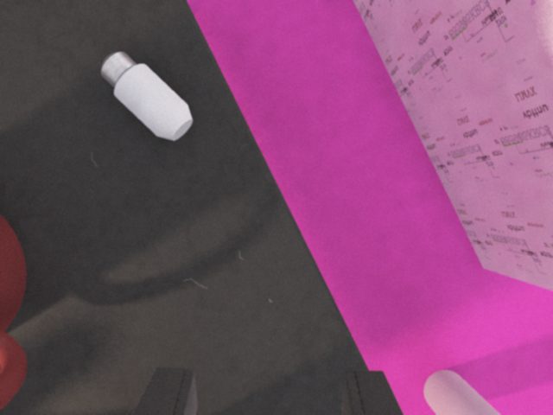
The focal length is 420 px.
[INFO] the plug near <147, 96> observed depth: 19.9 centimeters.
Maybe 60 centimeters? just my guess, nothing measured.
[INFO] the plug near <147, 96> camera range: 19.9 centimeters.
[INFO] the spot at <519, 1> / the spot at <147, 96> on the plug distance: 44.9 centimeters.
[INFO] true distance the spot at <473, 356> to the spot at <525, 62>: 64.8 centimeters.
